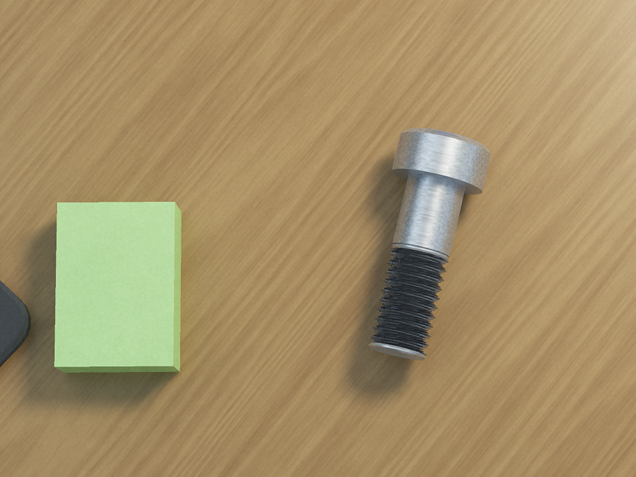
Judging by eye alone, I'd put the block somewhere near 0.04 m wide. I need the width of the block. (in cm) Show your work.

Distance from the camera ~ 77.8 cm
Edge pixels: (56, 286), (180, 287)
Size in pixels = sqrt((180 - 56)**2 + (287 - 286)**2) = 124 px
Focal length ~ 2370 px
True size = distance from the camera * size in pixels / focal length = 77.8 * 124 / 2370 = 4.1 cm
